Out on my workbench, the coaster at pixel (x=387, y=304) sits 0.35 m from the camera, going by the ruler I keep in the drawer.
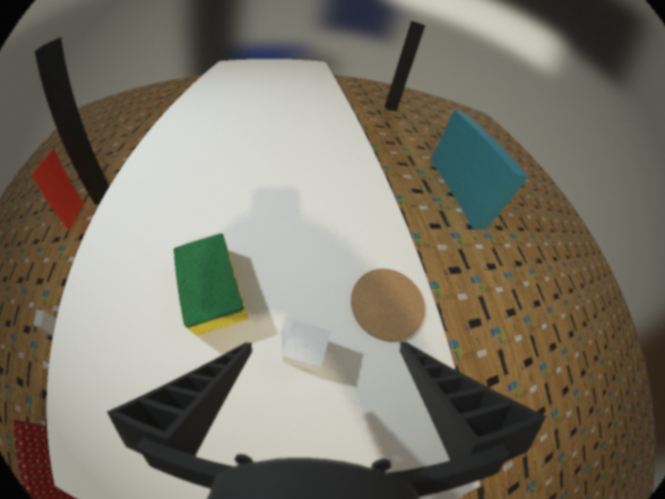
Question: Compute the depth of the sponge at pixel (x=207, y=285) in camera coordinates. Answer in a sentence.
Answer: The camera is 0.283 m from the sponge at pixel (x=207, y=285).

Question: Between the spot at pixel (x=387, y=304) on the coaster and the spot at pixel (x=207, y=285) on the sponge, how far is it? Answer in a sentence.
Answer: I get 0.252 m.

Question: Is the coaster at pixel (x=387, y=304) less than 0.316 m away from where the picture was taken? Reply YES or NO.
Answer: NO

